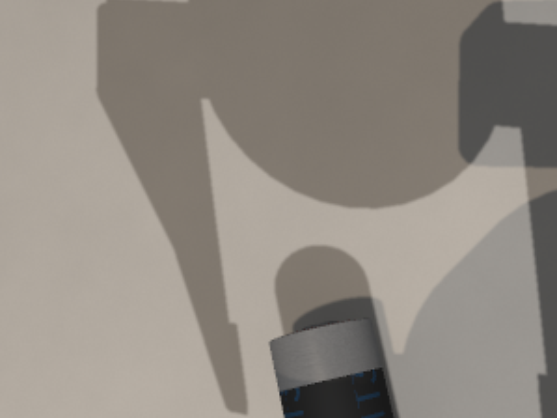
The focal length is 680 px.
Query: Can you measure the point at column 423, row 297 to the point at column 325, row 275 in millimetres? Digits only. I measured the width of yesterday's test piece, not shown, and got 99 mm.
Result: 28
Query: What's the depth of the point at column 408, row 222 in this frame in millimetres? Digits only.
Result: 177
